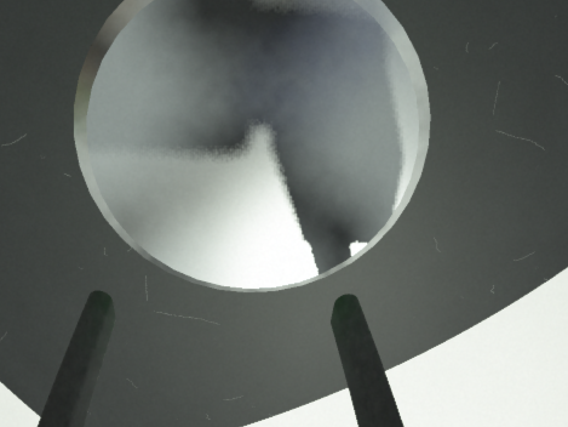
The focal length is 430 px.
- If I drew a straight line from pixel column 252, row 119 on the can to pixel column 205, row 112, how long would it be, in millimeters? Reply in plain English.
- Straight line: 8mm.
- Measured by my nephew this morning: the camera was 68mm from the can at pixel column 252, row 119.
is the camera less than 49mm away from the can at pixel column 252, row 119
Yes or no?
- No.
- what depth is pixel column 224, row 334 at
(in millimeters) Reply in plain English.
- 245mm.
